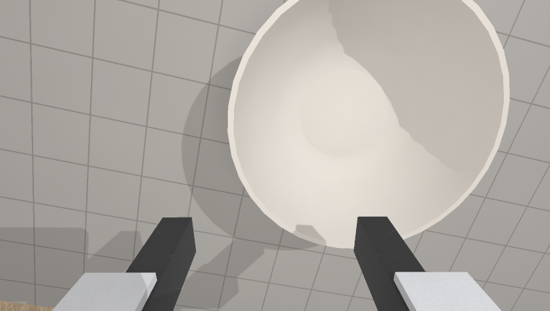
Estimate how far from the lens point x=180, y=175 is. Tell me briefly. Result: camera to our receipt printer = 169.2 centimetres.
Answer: 19.8 centimetres, roughly.
